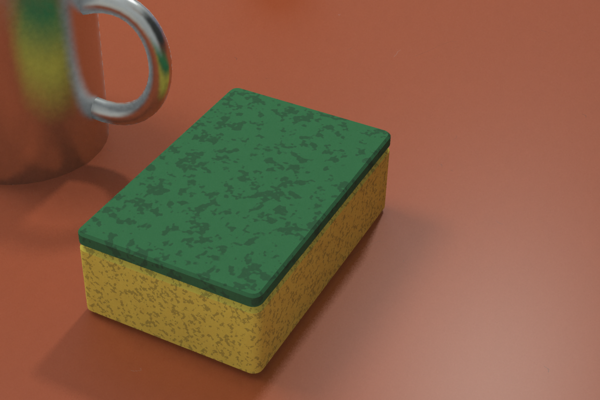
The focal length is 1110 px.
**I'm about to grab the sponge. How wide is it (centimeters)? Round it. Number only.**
8

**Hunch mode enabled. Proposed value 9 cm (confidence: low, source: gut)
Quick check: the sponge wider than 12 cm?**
No

